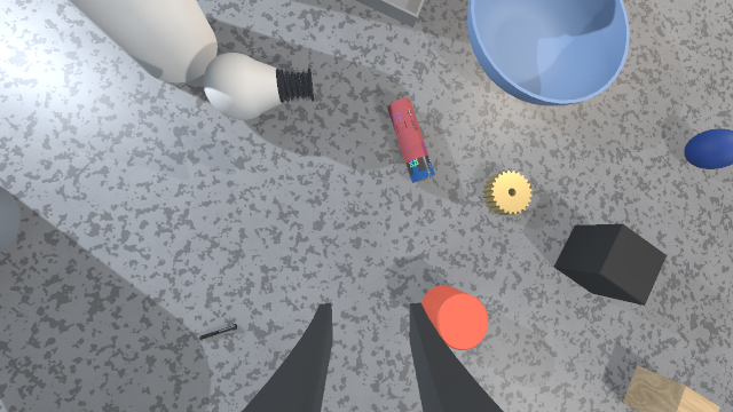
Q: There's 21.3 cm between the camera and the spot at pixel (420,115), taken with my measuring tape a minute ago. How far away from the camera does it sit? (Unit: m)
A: 0.213 meters.
